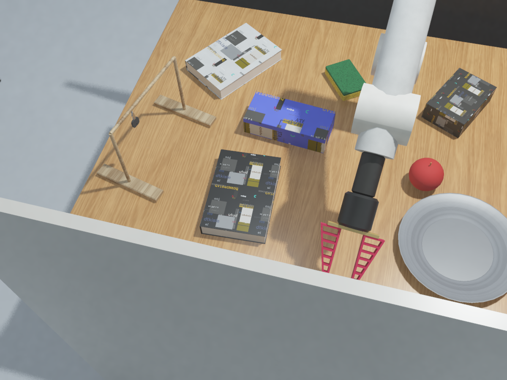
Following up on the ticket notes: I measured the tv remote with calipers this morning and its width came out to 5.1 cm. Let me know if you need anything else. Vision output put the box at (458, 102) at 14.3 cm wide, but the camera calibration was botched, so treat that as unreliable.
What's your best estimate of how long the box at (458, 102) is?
15.9 cm.
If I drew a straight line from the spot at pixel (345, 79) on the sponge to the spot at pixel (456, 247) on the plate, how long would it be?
48.9 cm.
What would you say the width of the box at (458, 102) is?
10.6 cm.
